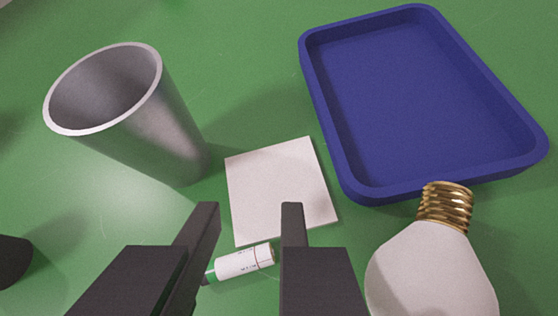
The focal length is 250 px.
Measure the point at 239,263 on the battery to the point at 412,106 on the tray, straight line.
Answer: The distance from the point at 239,263 on the battery to the point at 412,106 on the tray is 7.2 inches.
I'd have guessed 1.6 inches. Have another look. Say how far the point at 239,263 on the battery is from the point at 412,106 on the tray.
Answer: Straight-line distance, the point at 239,263 on the battery to the point at 412,106 on the tray: 7.2 inches.
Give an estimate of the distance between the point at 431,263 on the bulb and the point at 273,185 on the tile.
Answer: The point at 431,263 on the bulb and the point at 273,185 on the tile are 4.4 inches apart.
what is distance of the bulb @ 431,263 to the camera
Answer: The depth of the bulb @ 431,263 is 4.3 inches.
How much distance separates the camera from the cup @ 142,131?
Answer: The range from the camera to the cup @ 142,131 is 5.3 inches.
